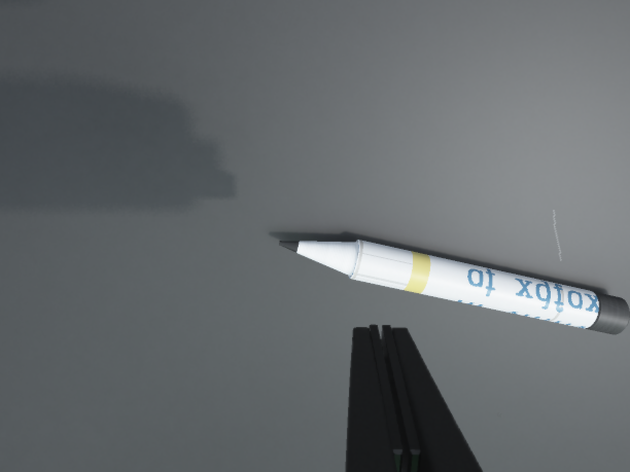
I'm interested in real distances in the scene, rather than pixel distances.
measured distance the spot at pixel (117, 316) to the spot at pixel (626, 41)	222 mm.
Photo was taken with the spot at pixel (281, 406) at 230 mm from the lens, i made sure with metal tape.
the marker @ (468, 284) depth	193 mm.
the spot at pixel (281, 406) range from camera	230 mm.
